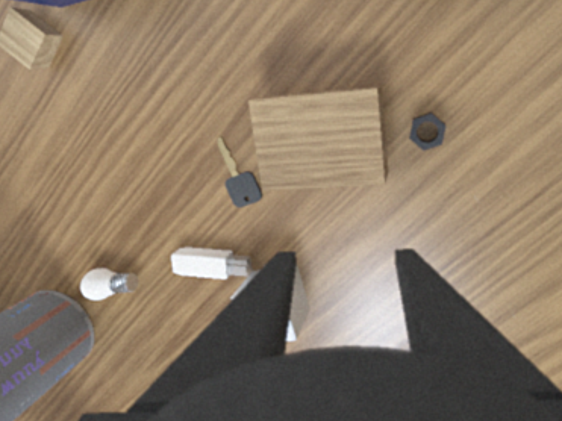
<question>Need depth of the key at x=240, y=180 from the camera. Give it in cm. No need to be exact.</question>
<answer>28</answer>
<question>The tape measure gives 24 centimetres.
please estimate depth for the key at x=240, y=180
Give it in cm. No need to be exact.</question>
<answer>24</answer>
